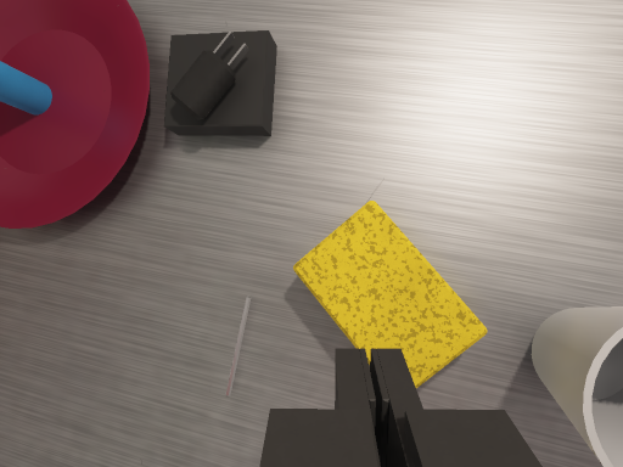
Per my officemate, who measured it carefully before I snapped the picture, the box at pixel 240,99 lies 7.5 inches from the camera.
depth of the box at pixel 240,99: 7.5 inches.
